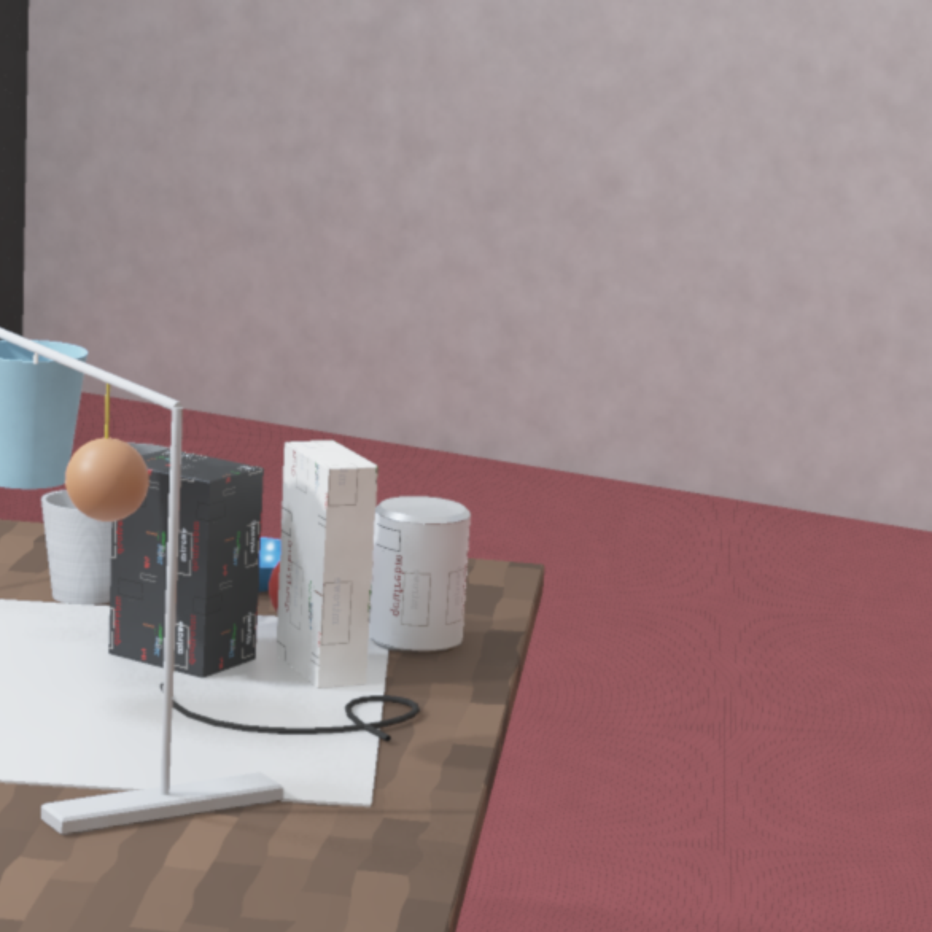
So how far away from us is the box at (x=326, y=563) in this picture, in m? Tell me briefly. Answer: About 1.94 m from the camera.
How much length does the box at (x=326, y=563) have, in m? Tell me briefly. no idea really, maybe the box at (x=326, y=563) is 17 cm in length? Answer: Maybe 0.18 m.
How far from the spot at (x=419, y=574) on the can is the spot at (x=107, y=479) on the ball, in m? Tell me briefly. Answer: Roughly 0.4 m in a straight line.
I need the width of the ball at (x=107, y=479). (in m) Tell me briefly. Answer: It measures about 0.05 m.
